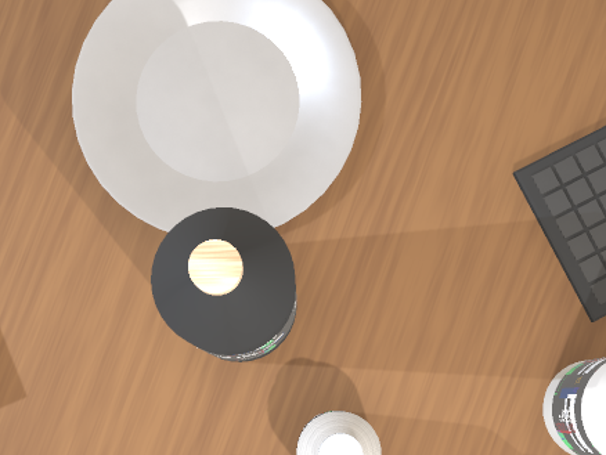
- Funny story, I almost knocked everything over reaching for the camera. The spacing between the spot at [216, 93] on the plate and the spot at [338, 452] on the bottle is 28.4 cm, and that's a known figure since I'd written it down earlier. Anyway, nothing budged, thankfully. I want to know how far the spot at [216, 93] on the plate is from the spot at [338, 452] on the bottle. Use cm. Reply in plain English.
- You said it's 28.4 cm.
